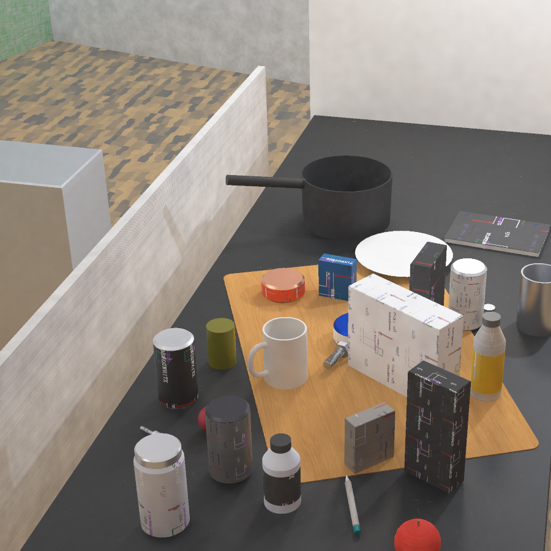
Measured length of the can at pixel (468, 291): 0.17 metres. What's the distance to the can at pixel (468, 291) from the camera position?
The camera is 2.49 metres from the can at pixel (468, 291).

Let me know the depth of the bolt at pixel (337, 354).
The camera is 2.41 metres from the bolt at pixel (337, 354).

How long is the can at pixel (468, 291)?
Using the given value, 0.17 metres.

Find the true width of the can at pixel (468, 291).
0.08 metres

